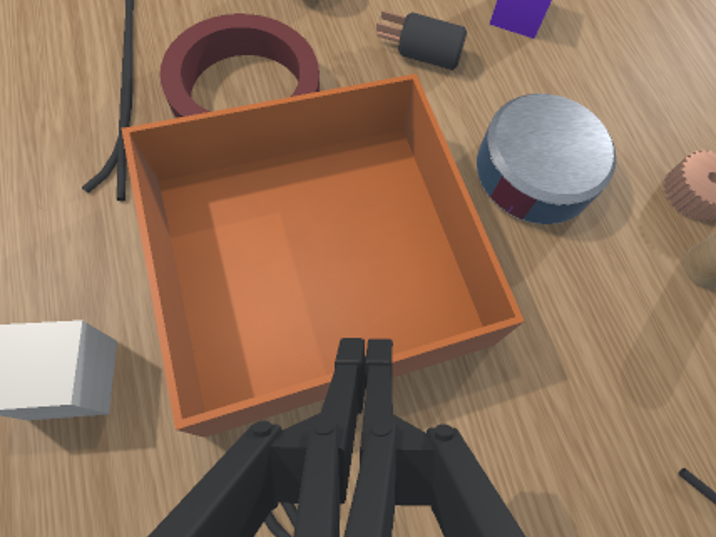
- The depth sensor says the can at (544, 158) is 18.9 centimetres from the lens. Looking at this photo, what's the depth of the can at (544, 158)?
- 18.9 centimetres.
